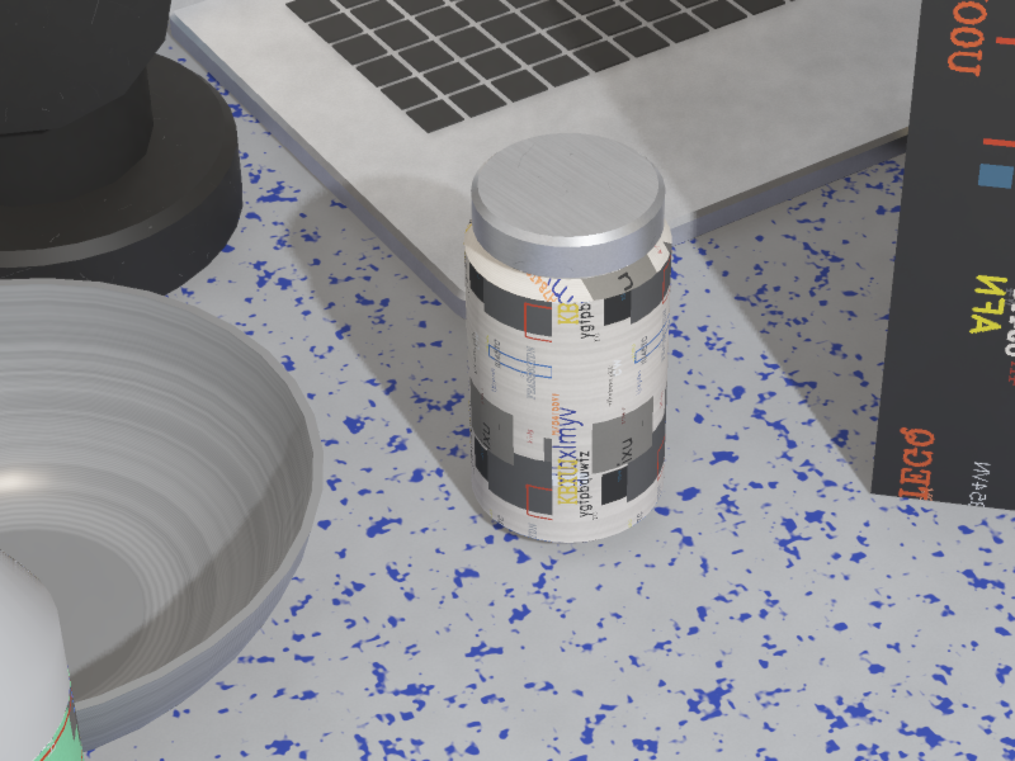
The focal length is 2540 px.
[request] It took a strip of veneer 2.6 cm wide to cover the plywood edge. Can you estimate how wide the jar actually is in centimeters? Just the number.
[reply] 6
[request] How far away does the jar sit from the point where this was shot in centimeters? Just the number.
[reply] 73.5
